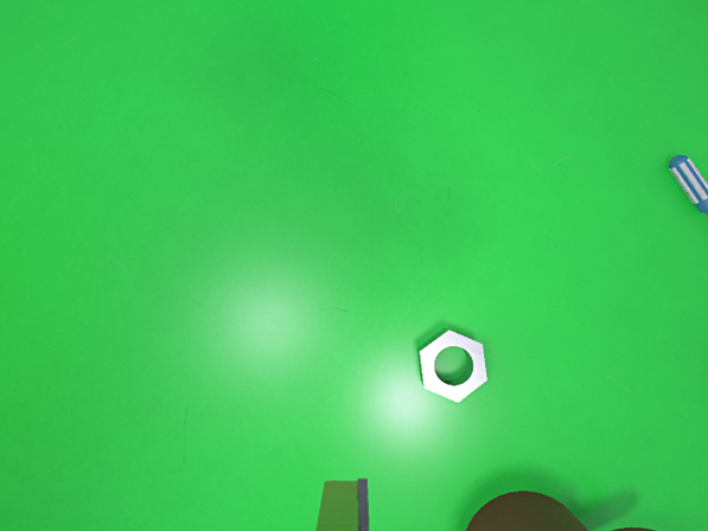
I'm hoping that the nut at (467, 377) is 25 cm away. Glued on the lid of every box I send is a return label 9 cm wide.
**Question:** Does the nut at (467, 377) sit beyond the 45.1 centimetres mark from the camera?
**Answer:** no

